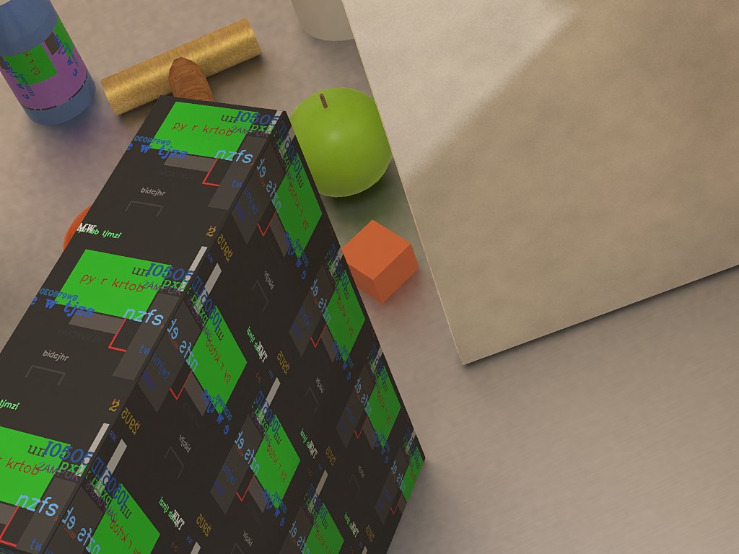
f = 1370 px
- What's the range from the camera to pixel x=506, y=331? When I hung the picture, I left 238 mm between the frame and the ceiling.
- Roughly 743 mm.
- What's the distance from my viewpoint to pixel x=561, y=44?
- That's 600 mm.
